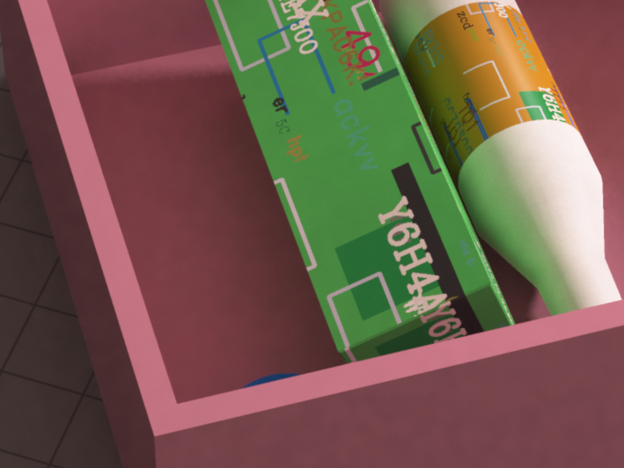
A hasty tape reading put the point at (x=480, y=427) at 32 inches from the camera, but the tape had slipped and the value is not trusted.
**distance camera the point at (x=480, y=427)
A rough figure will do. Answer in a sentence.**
The depth of the point at (x=480, y=427) is 37 inches.

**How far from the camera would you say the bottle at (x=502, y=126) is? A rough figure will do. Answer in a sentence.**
The bottle at (x=502, y=126) is at a depth of 41 inches.

